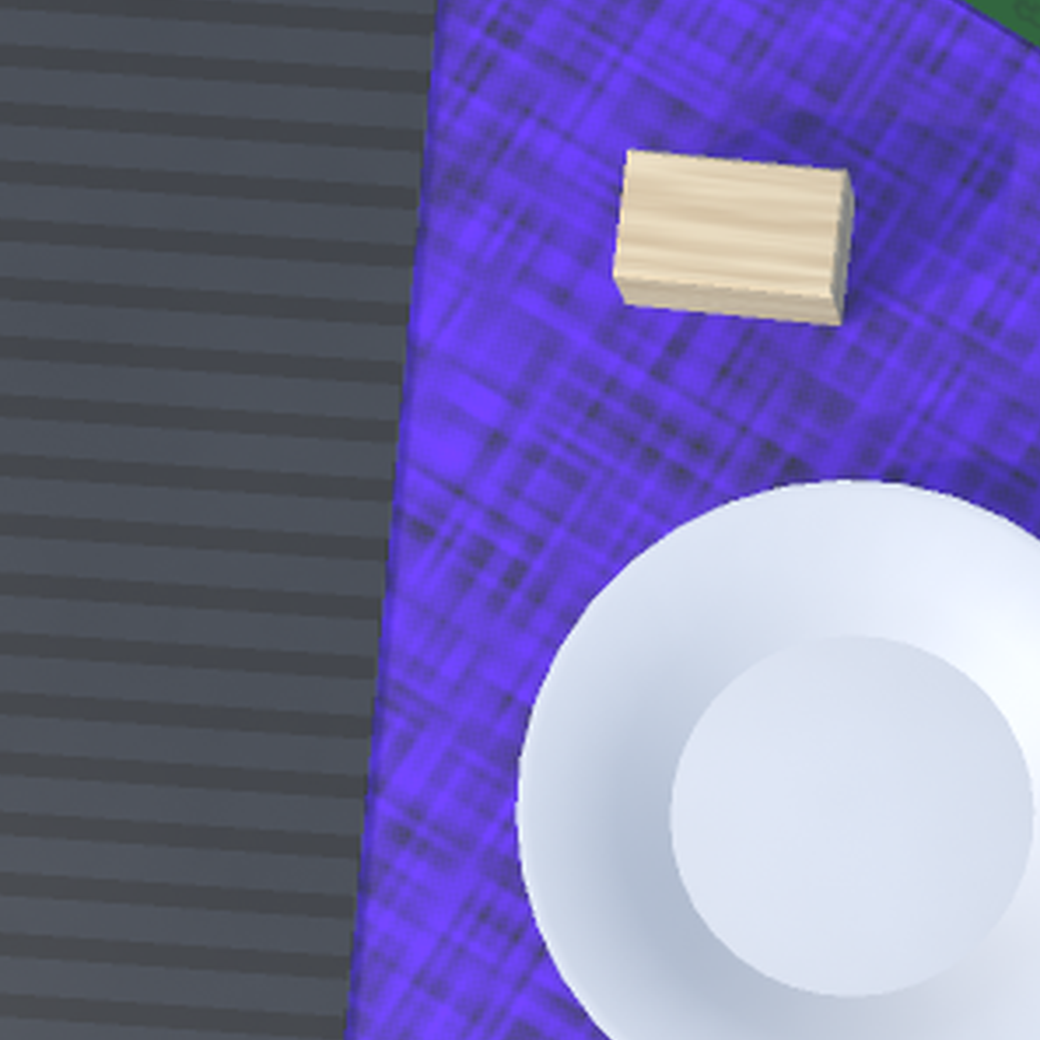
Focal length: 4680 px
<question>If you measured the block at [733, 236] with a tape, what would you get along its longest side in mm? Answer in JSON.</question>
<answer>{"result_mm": 50}</answer>
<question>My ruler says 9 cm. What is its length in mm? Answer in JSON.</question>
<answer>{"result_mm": 90}</answer>
